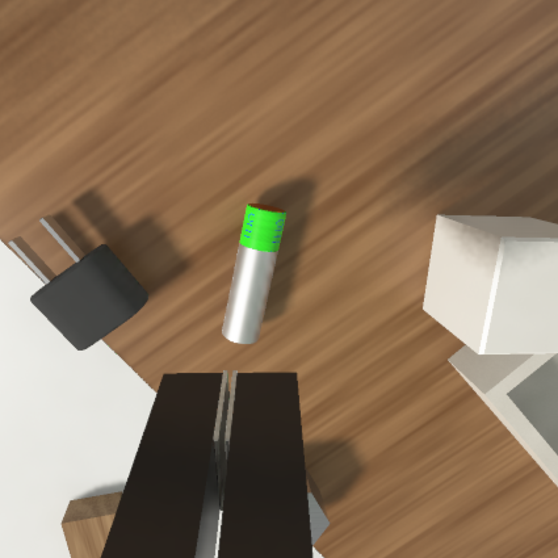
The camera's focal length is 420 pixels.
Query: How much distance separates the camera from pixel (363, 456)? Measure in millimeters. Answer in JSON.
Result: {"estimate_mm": 198}
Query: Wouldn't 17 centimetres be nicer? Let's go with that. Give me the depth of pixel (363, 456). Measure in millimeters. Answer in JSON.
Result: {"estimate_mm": 198}
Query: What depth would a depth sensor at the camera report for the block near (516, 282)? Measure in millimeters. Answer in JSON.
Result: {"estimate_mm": 134}
